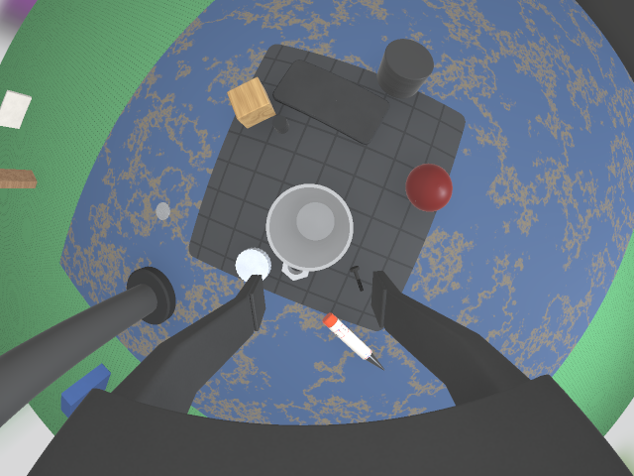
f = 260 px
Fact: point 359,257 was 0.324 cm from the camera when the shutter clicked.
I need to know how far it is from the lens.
0.324 cm can't be right. It looks like about 0.324 m.
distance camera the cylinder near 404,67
0.237 m
